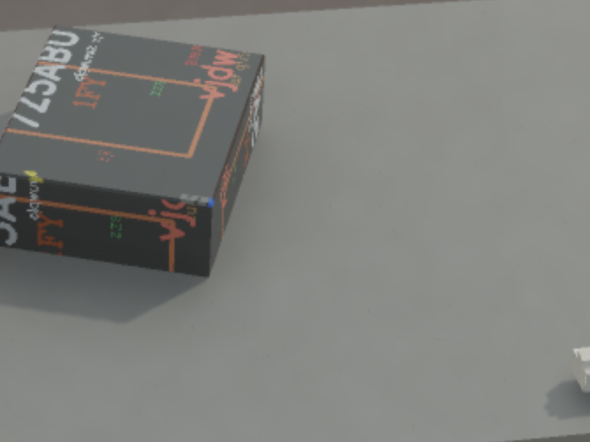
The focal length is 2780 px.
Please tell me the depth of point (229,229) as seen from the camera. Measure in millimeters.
855mm

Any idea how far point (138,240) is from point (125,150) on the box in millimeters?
29mm

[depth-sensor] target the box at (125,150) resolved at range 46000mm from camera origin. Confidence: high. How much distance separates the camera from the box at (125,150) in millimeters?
About 838mm, going by the photo. Is 46000mm a typo?

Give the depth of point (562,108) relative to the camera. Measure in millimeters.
920mm

